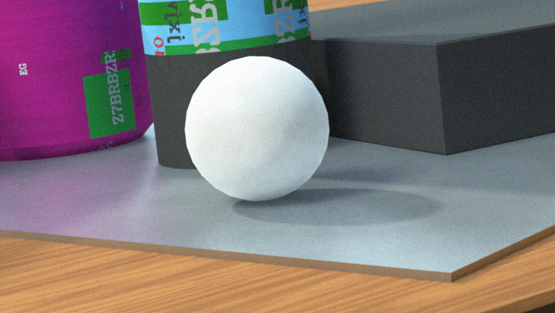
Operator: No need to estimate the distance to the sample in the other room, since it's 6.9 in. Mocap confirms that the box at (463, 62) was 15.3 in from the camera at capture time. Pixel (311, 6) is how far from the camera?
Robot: ~42.3 in
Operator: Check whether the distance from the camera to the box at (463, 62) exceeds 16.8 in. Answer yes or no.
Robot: no
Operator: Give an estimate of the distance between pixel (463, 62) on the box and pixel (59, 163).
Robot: ~5.4 in
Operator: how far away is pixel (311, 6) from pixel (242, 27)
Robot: ~26.6 in
